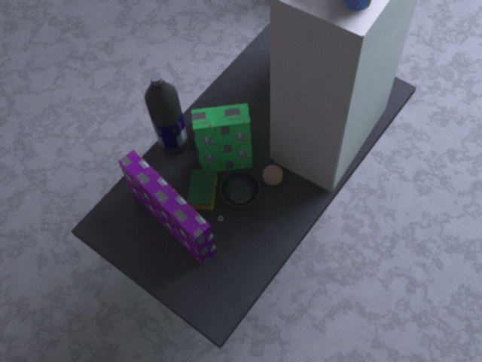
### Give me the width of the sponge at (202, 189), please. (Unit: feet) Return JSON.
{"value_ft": 0.2}

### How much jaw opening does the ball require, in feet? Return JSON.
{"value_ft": 0.2}

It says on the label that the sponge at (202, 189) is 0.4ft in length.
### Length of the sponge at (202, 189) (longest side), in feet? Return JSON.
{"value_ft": 0.4}

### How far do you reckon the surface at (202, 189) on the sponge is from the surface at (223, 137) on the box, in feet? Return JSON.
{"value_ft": 0.6}

